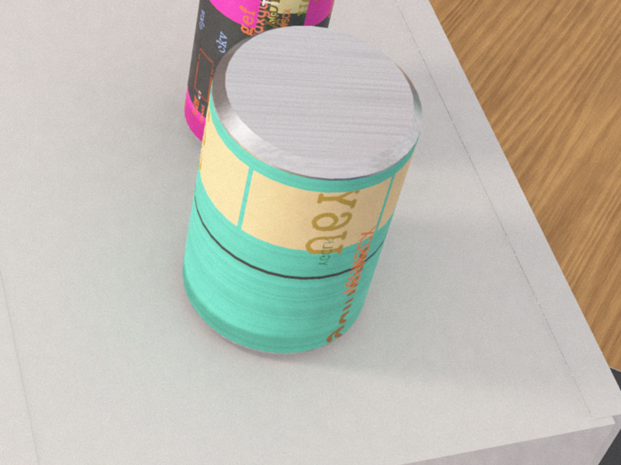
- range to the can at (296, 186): 46 cm
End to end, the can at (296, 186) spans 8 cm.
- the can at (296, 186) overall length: 8 cm
